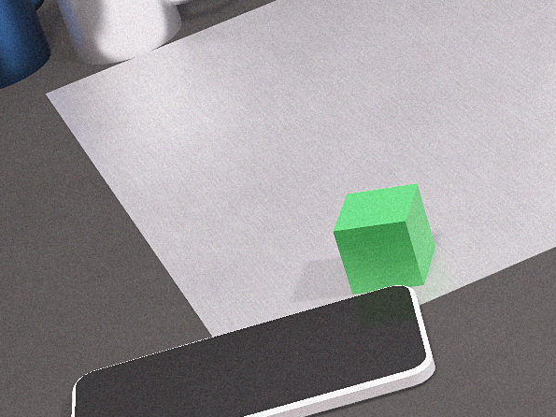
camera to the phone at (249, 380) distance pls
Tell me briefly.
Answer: The phone at (249, 380) sits about 87.9 cm away.
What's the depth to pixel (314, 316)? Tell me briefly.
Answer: 91.1 cm or so.
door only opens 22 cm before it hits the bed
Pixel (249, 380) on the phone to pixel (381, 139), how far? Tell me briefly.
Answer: approx 22.6 cm
